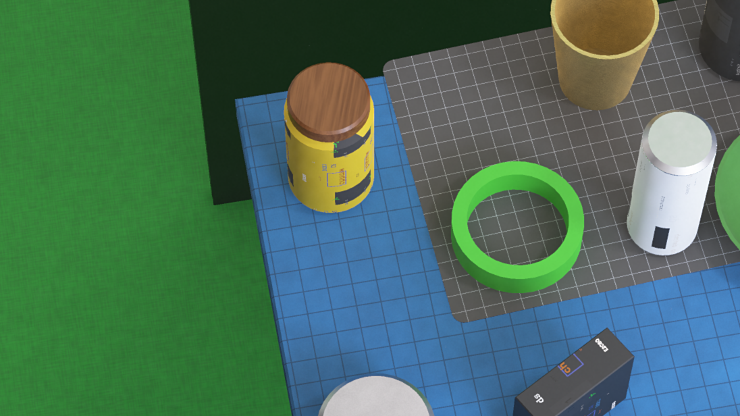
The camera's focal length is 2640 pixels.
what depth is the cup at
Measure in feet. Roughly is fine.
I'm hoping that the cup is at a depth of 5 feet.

7

